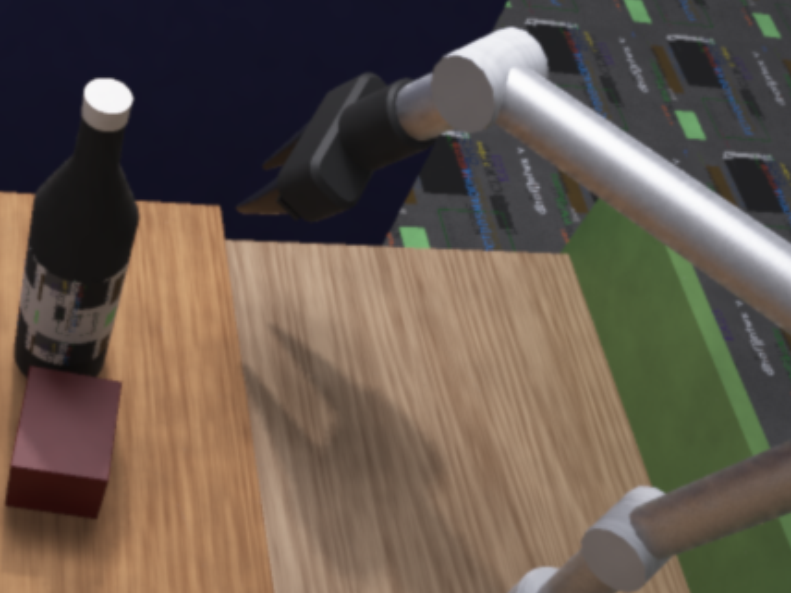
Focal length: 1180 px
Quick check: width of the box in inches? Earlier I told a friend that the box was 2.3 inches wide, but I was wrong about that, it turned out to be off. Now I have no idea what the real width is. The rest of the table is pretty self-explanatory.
2.8
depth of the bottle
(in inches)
32.5
